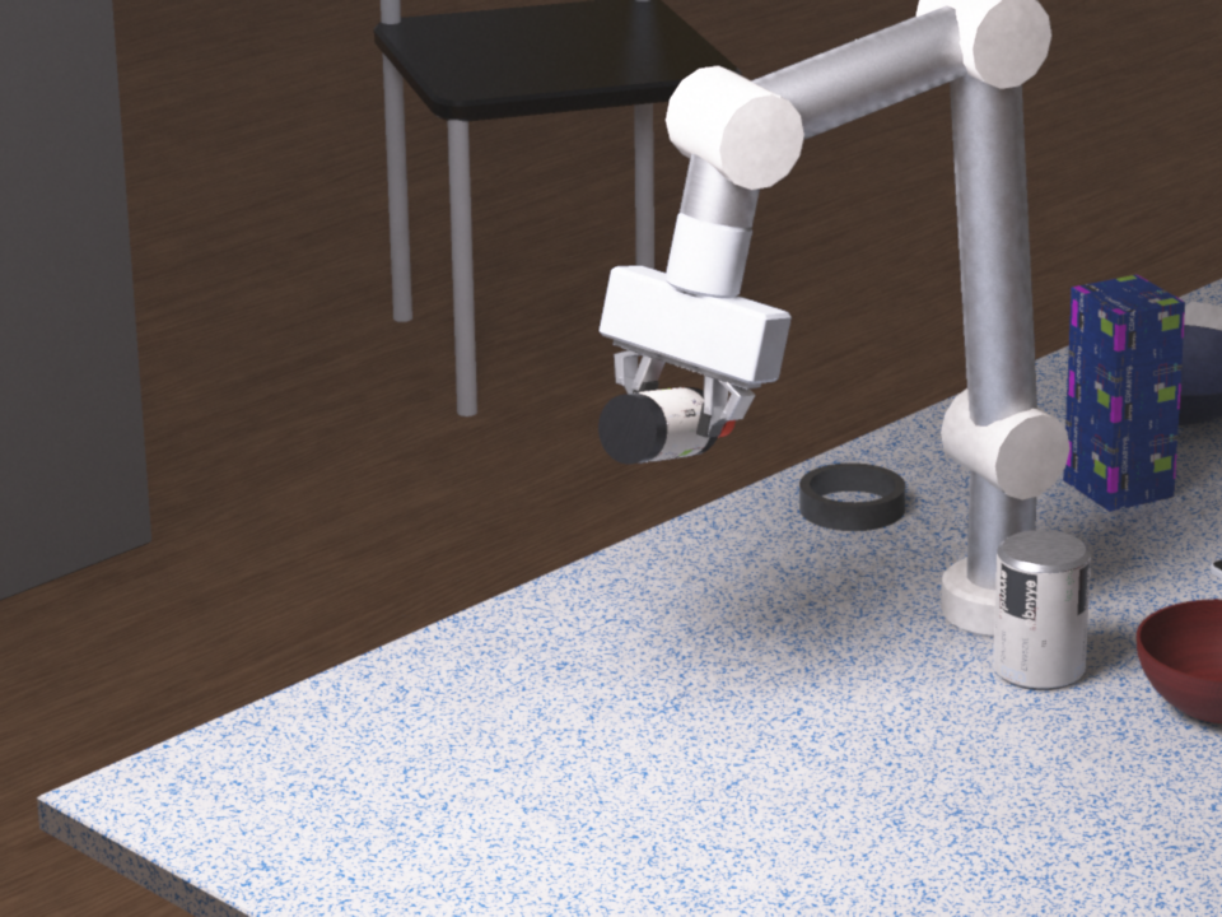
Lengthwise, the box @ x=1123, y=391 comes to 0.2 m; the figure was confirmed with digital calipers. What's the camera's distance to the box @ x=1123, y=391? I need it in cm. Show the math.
Actual size = 20.0 cm (from the question)
Opposite edges: (1119, 509), (1129, 276)
Apparent size = √((1129 - 1119)² + (509 - 276)²) = 233 px
Focal length ≈ 3450 px
Depth = focal length × actual size / apparent size = 3450 × 20.0 / 233 = 296.1 cm
